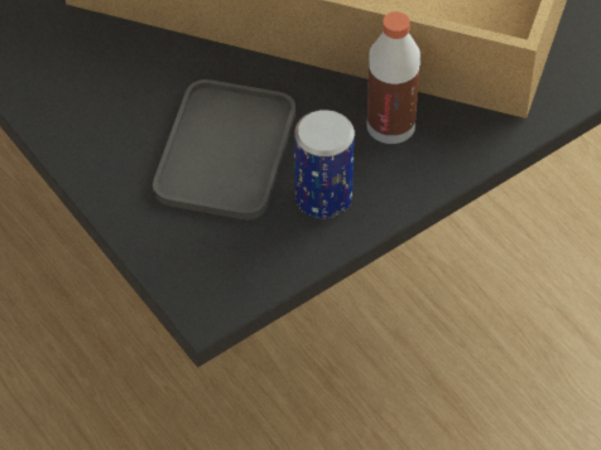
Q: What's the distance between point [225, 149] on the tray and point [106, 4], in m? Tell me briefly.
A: Estimated: 0.27m.
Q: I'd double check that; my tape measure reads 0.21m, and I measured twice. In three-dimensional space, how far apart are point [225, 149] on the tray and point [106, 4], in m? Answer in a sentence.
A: It comes to 0.21m.
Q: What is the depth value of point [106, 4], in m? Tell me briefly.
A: Depth: 1.74m.
